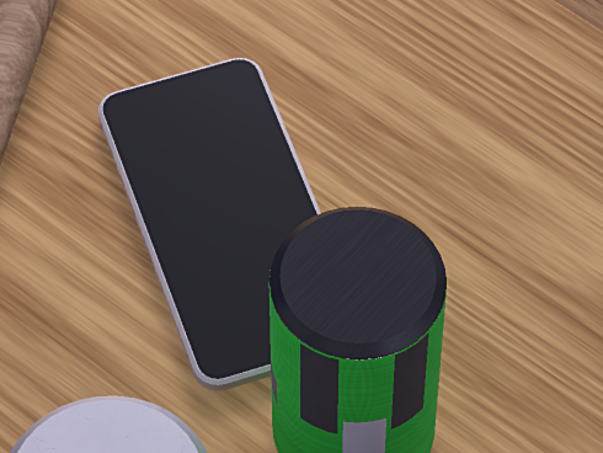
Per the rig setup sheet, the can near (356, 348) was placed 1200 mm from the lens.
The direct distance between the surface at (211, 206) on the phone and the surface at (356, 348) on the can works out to 219 mm.
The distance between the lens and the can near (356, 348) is 1200 mm.
